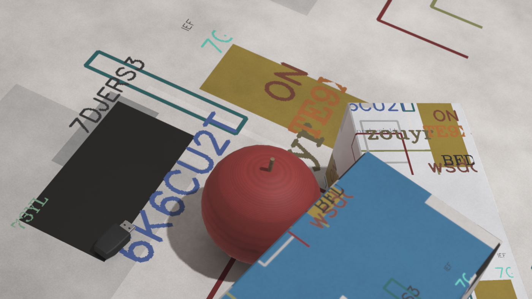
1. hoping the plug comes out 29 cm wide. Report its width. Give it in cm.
Around 1.4 cm.
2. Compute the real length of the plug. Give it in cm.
Around 2.7 cm.
